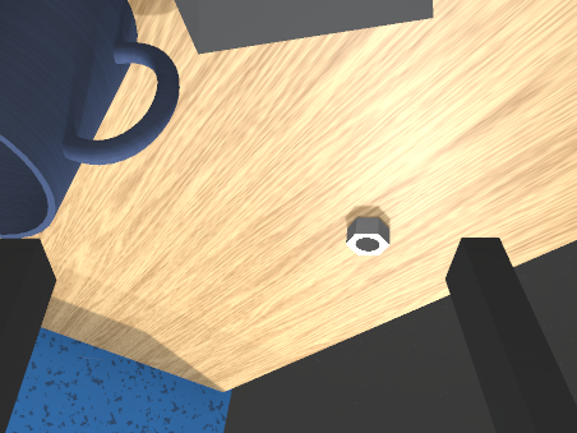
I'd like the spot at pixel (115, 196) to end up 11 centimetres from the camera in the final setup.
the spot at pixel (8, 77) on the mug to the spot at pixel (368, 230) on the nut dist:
23.8 centimetres
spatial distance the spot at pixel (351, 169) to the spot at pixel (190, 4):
15.6 centimetres
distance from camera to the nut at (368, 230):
35.9 centimetres
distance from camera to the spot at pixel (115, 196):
38.7 centimetres
